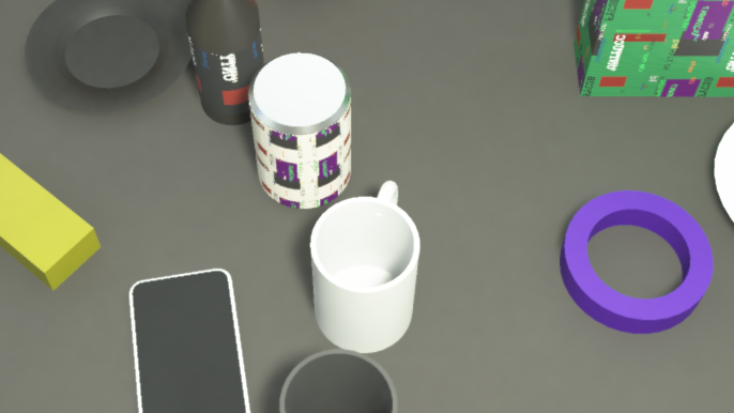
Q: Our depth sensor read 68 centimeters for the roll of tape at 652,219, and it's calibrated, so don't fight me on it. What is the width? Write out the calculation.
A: Distance from the camera ≈ 68.0 cm (given)
Edges: (568, 228), (702, 295)
Size in pixels = √((702 - 568)² + (295 - 228)²) = 150 px
Focal length ≈ 1120 px
True size = distance from the camera × size in pixels / focal length = 68.0 × 150 / 1120 = 9.1 cm
